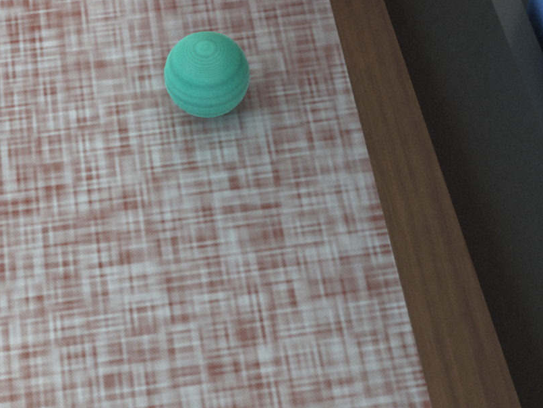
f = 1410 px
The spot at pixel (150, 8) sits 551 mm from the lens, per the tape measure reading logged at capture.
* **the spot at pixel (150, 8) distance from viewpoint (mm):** 551
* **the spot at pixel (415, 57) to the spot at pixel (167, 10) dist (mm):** 102
